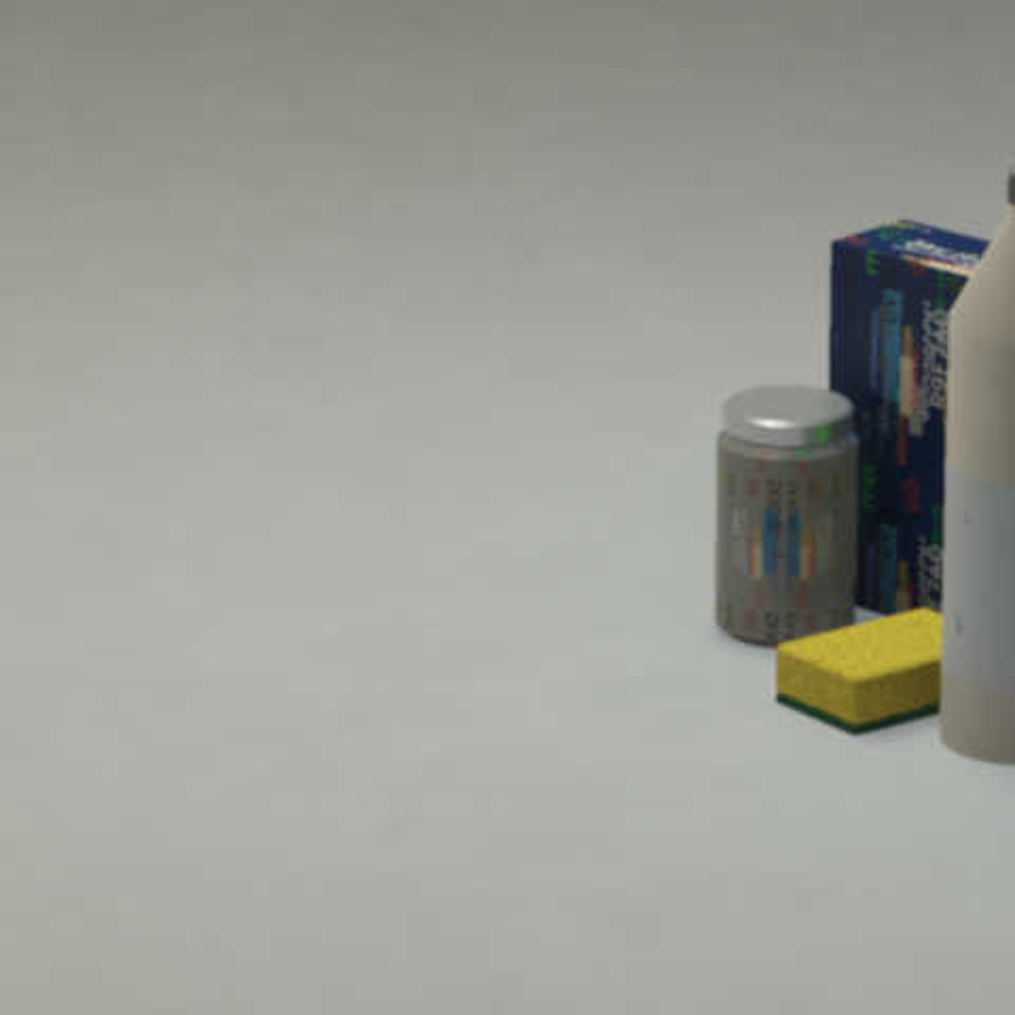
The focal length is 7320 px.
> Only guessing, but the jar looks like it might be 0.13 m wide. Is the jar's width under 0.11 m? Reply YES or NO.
YES.
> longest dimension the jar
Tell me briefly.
Estimated 0.14 m.
